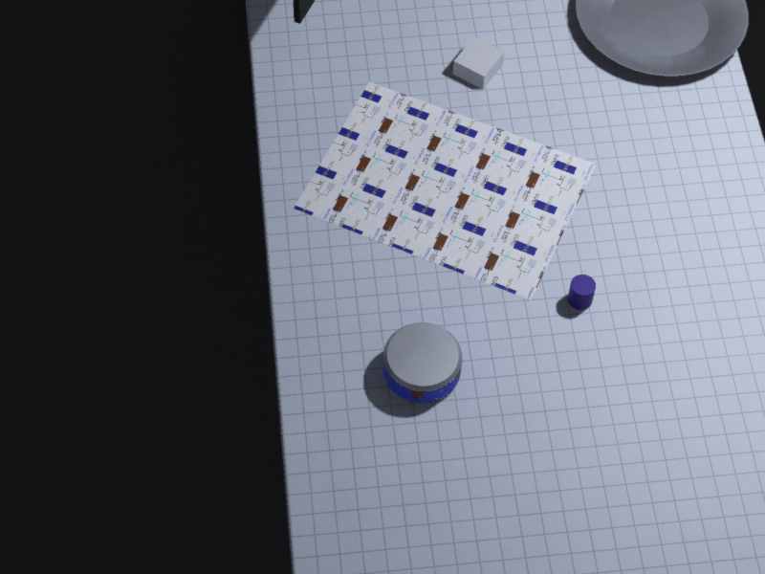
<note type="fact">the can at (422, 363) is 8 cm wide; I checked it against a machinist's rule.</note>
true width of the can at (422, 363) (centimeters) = 8
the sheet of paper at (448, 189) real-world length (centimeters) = 28
